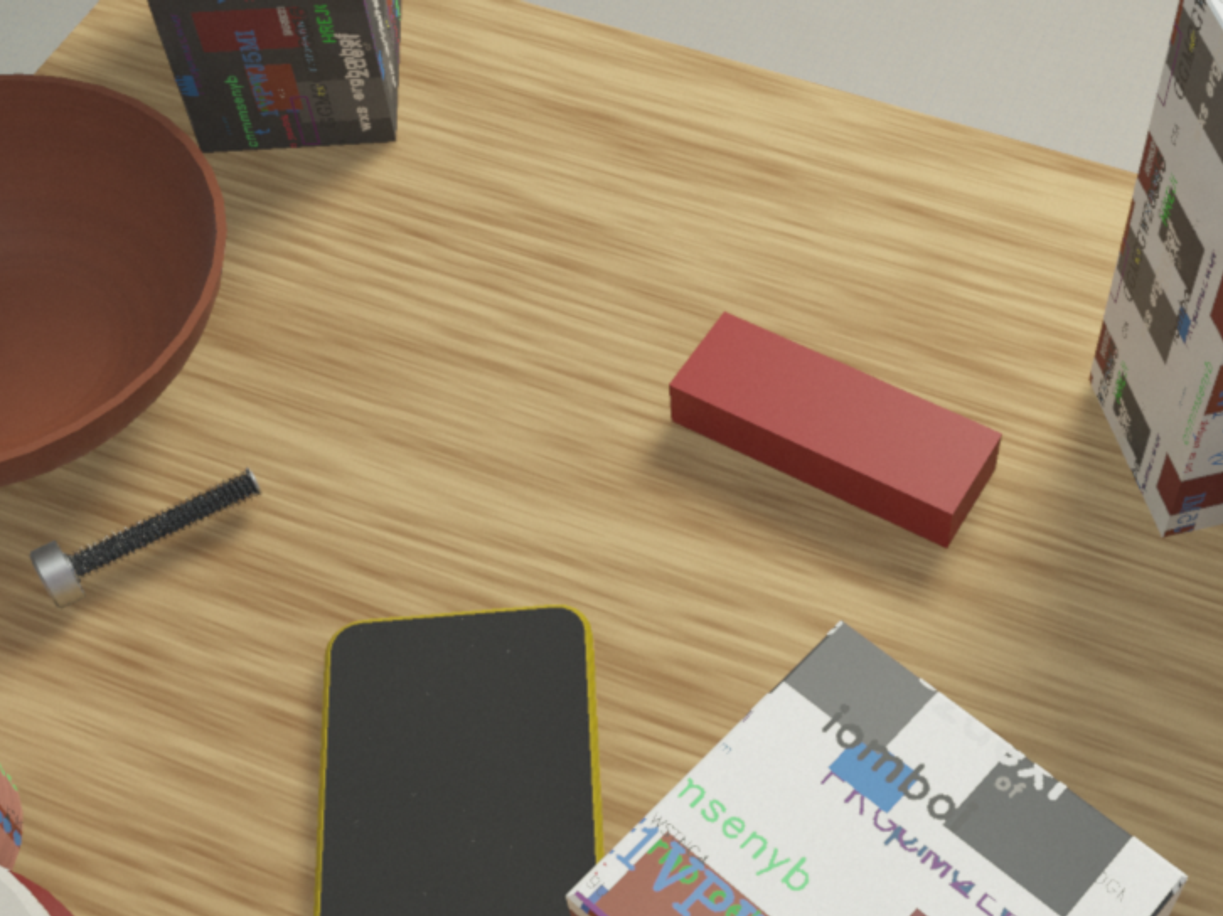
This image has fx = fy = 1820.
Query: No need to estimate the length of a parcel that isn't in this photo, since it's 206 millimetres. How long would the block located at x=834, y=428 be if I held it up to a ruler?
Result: 101 millimetres
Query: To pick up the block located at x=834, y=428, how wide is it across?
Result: 39 millimetres
